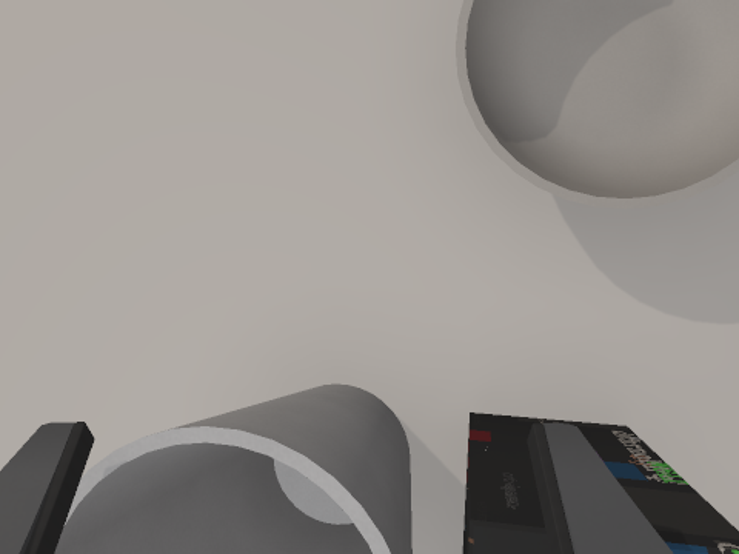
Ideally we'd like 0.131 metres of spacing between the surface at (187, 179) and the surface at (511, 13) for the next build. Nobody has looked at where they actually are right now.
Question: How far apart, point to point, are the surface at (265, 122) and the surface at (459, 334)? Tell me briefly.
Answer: Roughly 0.105 metres in a straight line.

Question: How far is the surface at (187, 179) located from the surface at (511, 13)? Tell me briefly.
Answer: Straight line: 0.13 metres.

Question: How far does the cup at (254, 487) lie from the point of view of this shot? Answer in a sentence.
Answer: It's roughly 0.206 metres from the lens.

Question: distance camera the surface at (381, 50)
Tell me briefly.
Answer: About 0.22 metres from the camera.

